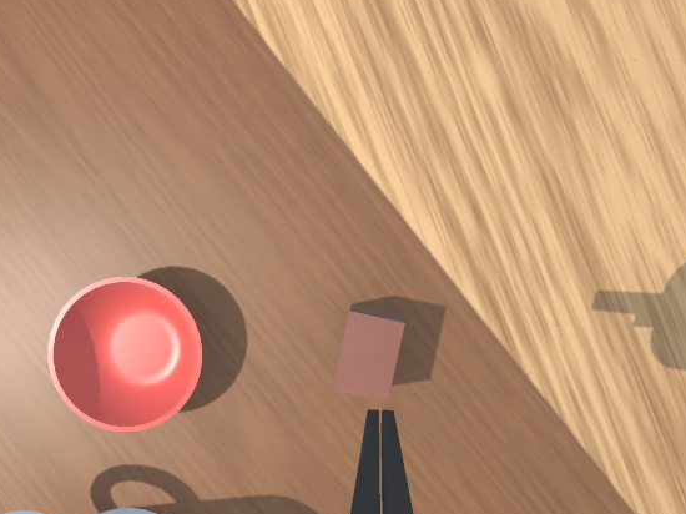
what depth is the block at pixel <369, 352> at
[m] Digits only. 0.273
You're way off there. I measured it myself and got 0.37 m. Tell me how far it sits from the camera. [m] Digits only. 0.37
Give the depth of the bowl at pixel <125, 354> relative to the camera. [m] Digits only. 0.417
